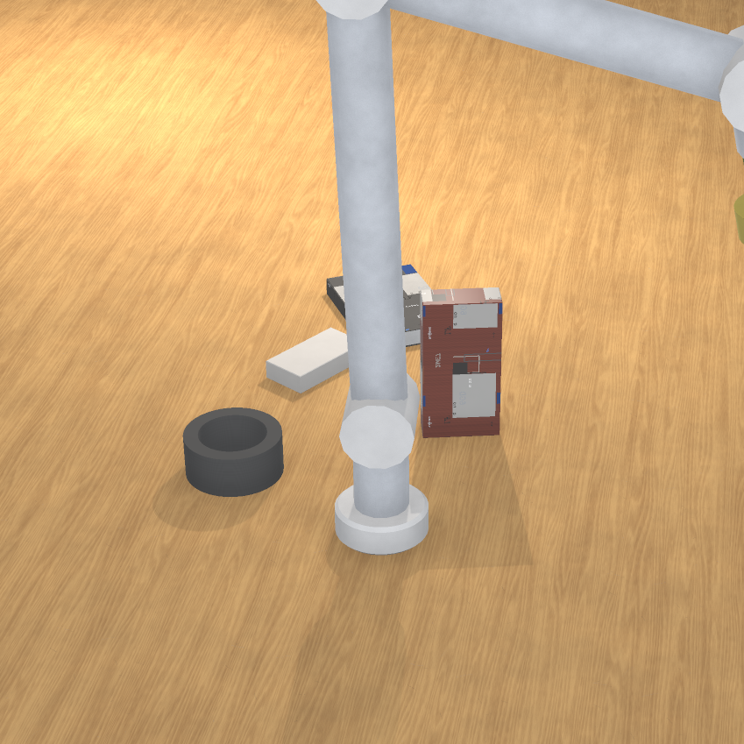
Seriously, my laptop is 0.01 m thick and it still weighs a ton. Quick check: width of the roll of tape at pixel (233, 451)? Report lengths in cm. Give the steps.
Distance ≈ 198.9 cm
Endpoints: (184, 454), (282, 449)
Apparent span = sqrt((282 - 184)^2 + (454 - 449)^2) = 98 px
Focal length ≈ 1830 px
Real span = distance * apparent span / focal length = 198.9 * 98 / 1830 = 10.7 cm
